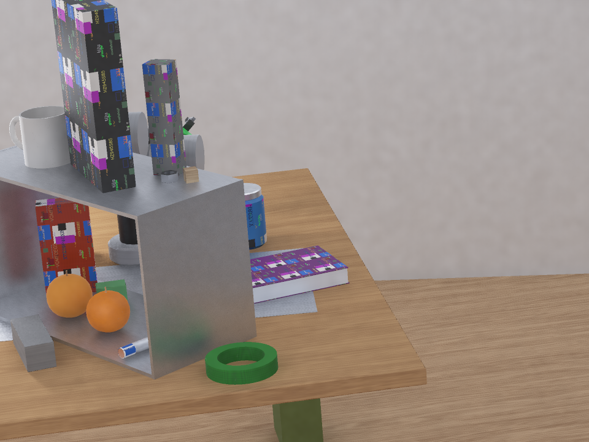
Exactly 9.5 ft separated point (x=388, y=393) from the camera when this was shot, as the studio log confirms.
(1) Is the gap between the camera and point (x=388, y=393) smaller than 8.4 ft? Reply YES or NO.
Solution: NO
